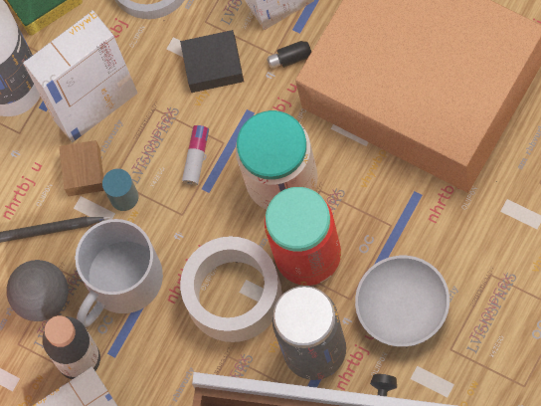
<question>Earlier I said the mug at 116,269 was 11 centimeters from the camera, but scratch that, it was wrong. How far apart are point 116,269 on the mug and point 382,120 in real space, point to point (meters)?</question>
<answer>0.34 metres</answer>
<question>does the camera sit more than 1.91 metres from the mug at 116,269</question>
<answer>yes</answer>
